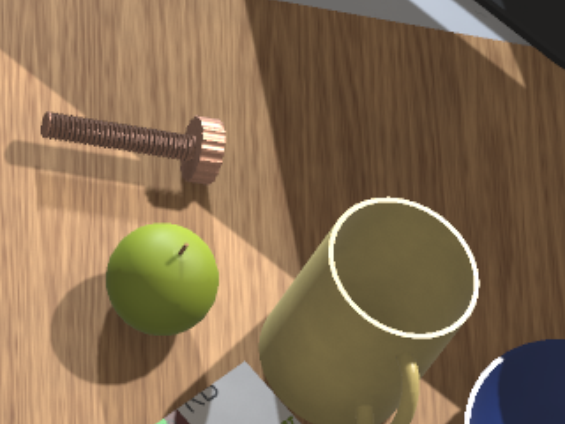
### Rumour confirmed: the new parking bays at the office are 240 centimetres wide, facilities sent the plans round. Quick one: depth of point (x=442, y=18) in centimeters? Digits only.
382

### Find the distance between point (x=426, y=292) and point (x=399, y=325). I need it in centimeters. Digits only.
4

